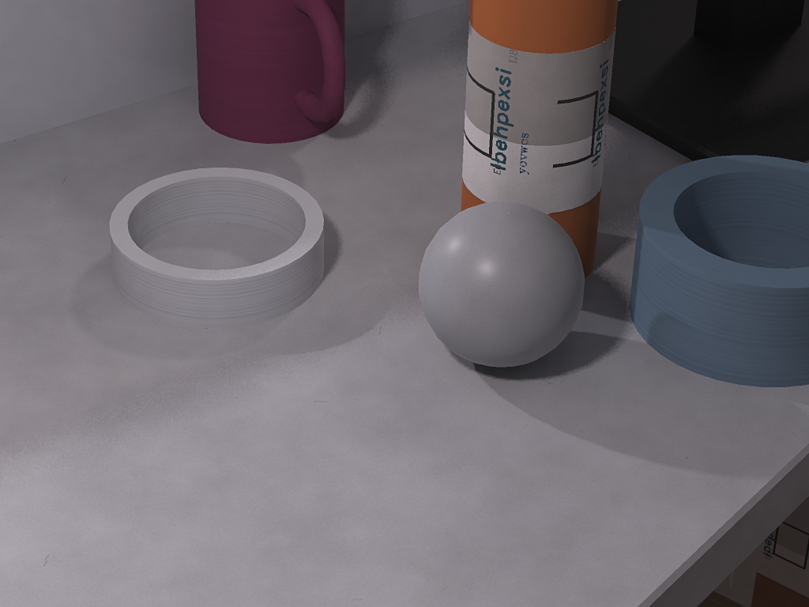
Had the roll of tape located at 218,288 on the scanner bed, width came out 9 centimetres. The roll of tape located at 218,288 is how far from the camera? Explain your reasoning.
Real size ≈ 9.0 cm (as stated)
Edges: (111, 248), (323, 248)
Apparent size = 323 − 111 = 212 px
Focal length ≈ 2040 px
Distance = focal length × real size ÷ apparent size = 2040 × 9.0 ÷ 212 = 86.6 cm
